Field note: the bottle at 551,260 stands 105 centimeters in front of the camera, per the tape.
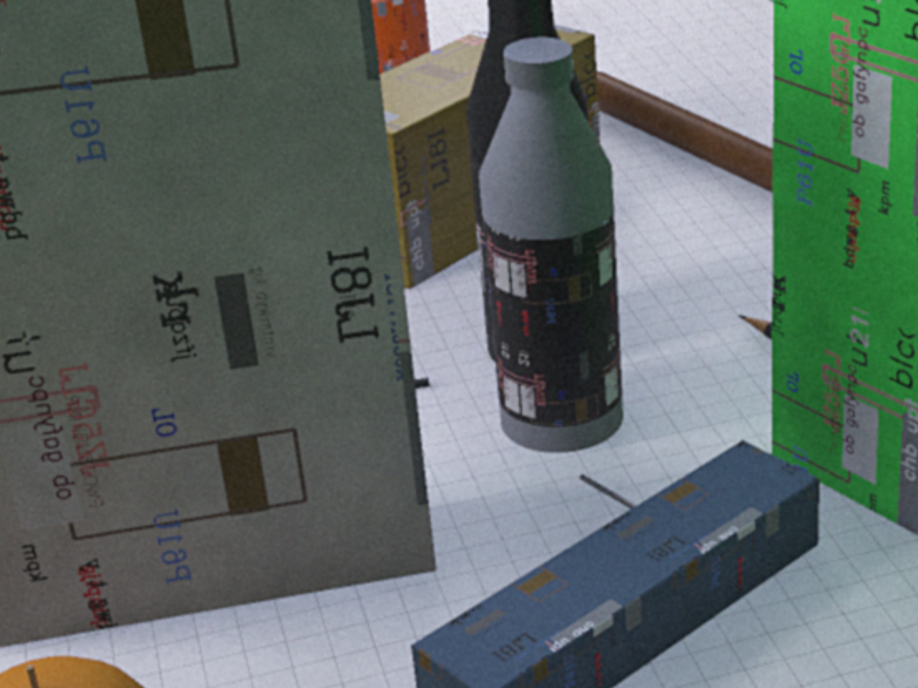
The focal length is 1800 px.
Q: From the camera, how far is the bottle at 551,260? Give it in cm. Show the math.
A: Depth = 105.0 cm (from the question)
Answer: 105.0 cm
